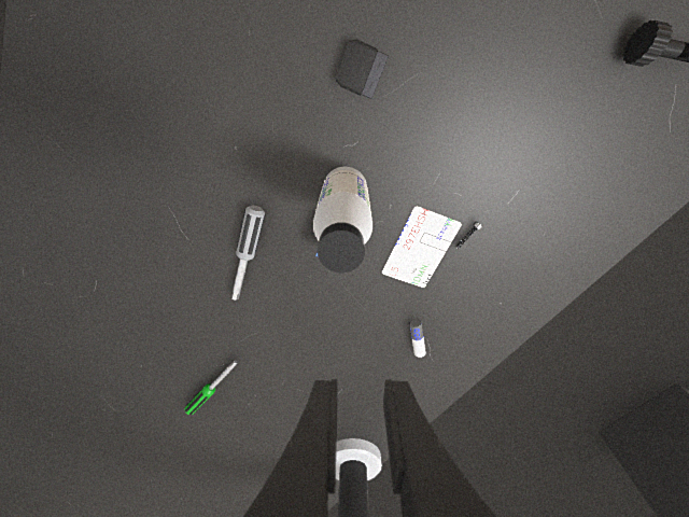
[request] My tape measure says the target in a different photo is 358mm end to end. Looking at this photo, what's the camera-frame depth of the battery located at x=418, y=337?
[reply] about 398mm
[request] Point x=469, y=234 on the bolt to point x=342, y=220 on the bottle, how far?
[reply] about 182mm
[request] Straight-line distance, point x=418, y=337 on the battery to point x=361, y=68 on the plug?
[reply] about 293mm
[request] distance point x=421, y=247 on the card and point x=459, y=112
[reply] about 135mm
